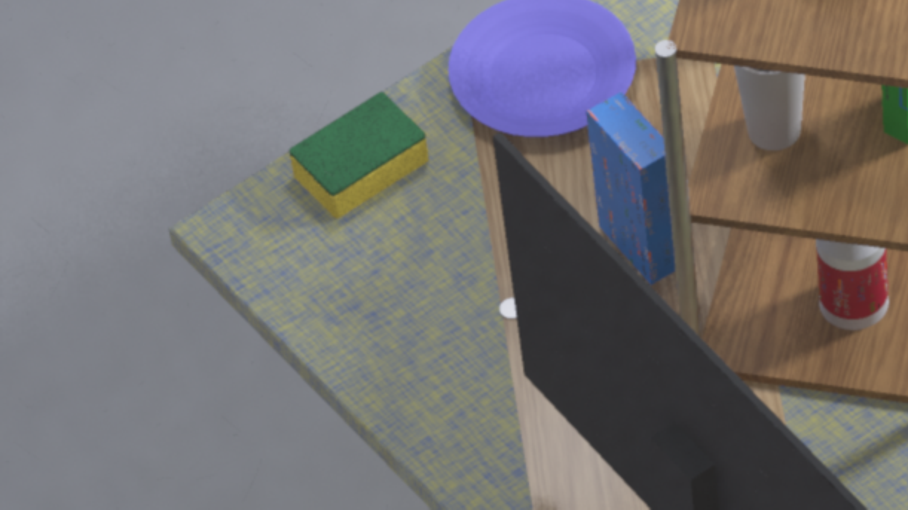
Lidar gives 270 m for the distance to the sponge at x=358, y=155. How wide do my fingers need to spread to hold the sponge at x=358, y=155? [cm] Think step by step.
270 m can't be right, so I'll go by the picture.
Distance ≈ 482.6 cm
Endpoints: (337, 120), (381, 190)
Size in the image = sqrt((381 - 337)^2 + (190 - 120)^2) = 83 px
Focal length ≈ 5210 px
Real size = distance * size in the image / focal length = 482.6 * 83 / 5210 = 7.7 cm
